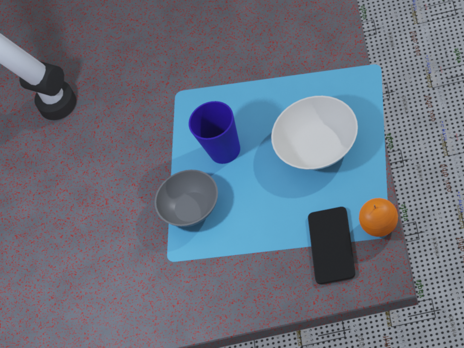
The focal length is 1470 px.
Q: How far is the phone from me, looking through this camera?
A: 250 cm
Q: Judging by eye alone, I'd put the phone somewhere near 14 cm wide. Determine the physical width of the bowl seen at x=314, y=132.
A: 15 cm
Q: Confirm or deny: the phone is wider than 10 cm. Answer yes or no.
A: no
